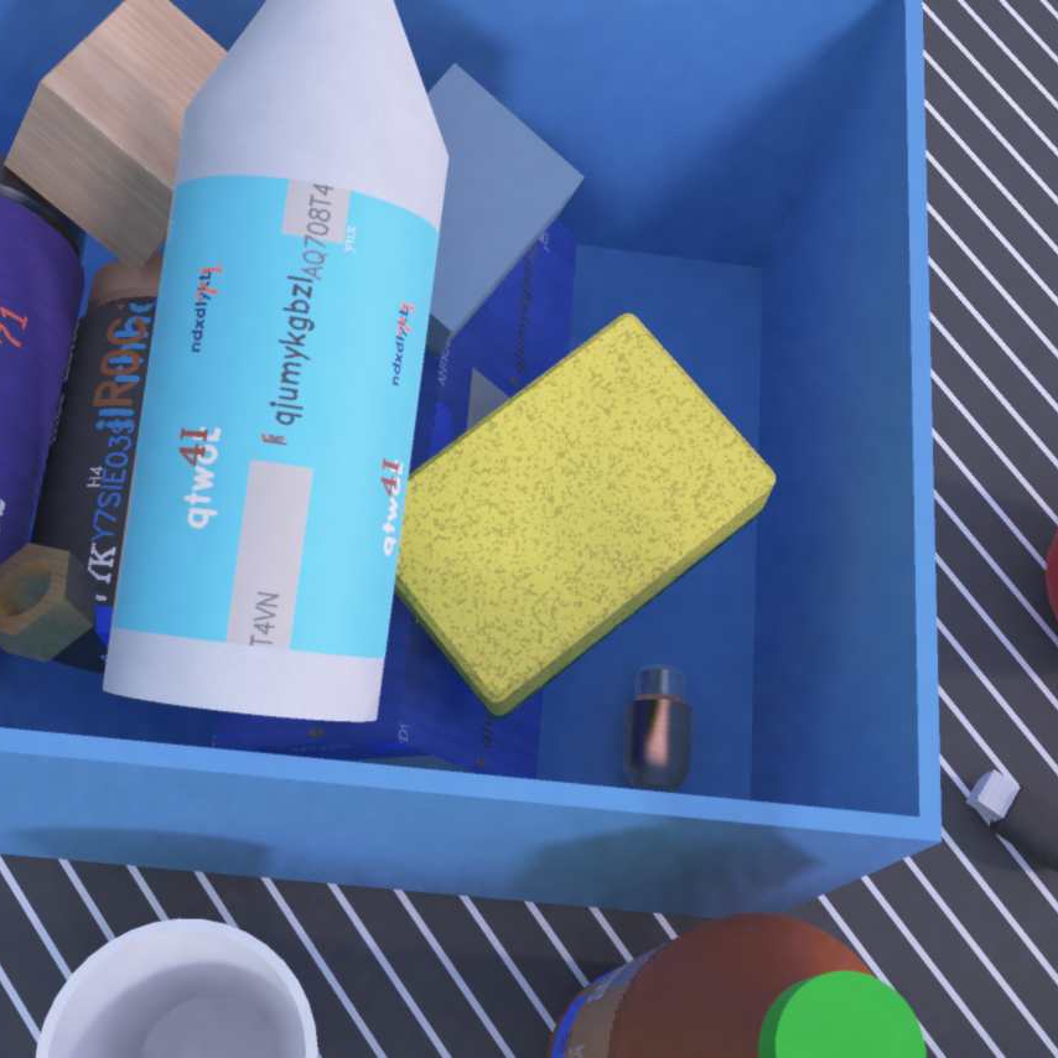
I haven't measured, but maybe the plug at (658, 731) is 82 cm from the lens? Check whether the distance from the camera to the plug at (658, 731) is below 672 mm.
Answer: Yes
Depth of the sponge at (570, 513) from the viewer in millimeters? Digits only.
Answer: 414
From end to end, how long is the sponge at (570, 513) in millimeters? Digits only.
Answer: 101
